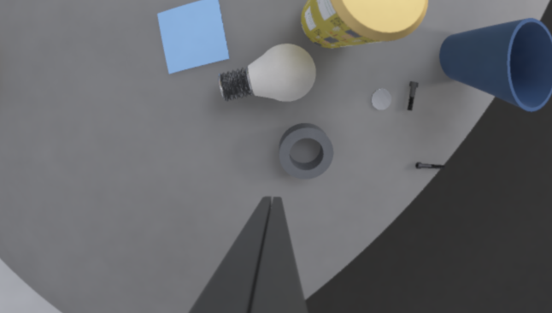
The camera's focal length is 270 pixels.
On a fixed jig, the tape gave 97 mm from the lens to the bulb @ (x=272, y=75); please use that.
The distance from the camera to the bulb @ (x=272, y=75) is 97 mm.
